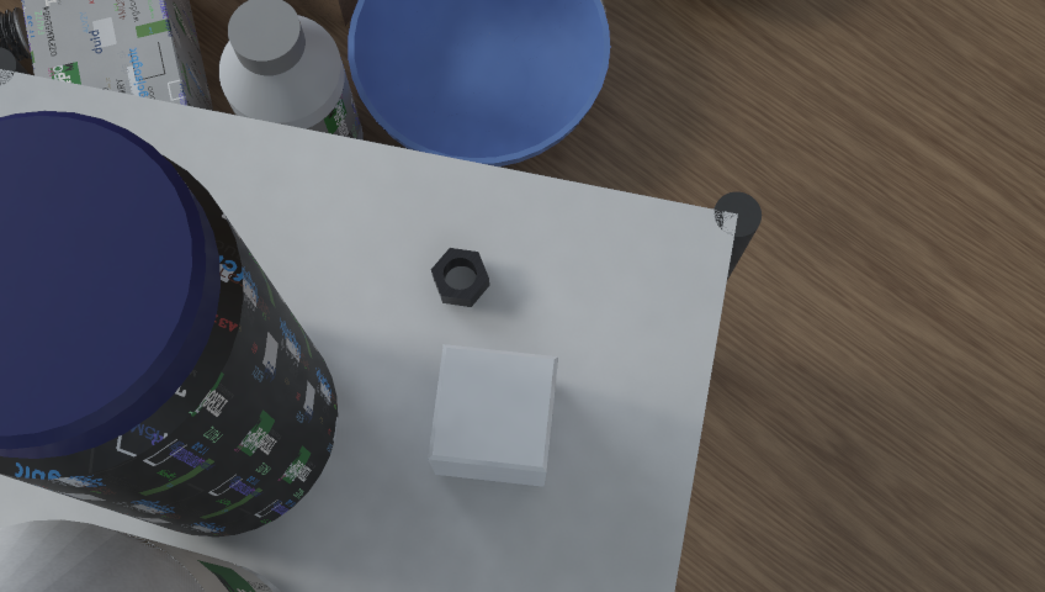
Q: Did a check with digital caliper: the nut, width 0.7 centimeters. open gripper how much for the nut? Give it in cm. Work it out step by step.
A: Physical span = 0.7 cm (your figure)
So the width is 0.7 cm.
